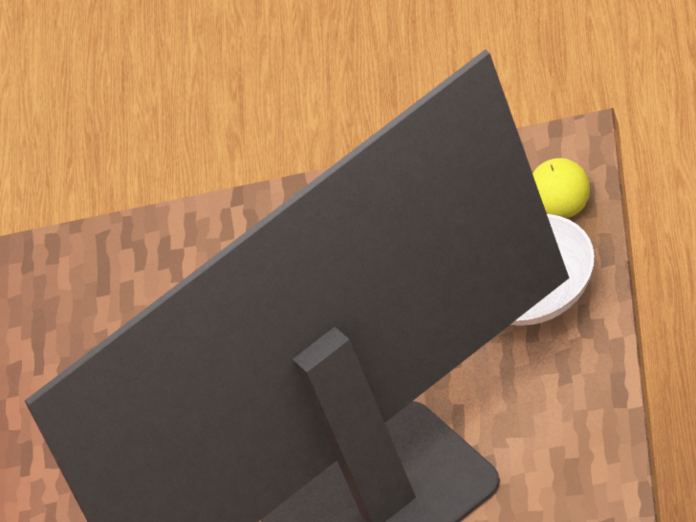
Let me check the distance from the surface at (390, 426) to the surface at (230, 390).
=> around 1.1 feet
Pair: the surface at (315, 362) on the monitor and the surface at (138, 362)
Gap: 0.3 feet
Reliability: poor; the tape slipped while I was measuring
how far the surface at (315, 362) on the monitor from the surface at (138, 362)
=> around 0.7 feet
